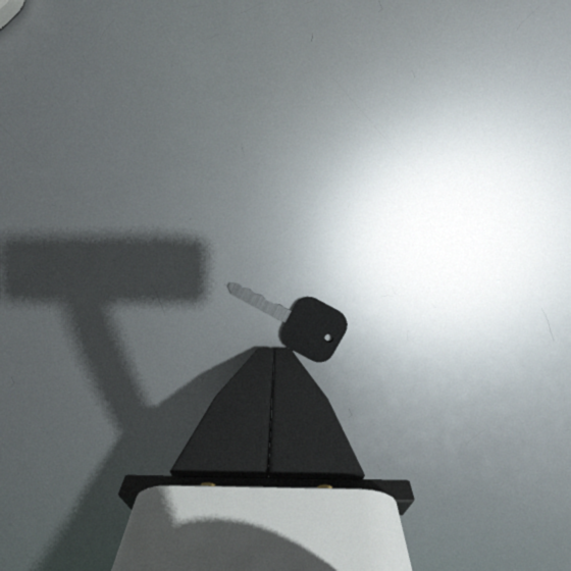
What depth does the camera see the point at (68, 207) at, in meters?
around 0.149 metres
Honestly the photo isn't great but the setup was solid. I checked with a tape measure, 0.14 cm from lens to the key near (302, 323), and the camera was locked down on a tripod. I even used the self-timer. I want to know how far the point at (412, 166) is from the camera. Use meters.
around 0.131 metres
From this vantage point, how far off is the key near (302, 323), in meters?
0.14 cm can't be right. It looks like about 0.14 metres.
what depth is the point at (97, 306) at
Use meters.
around 0.153 metres
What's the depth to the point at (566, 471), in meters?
around 0.139 metres
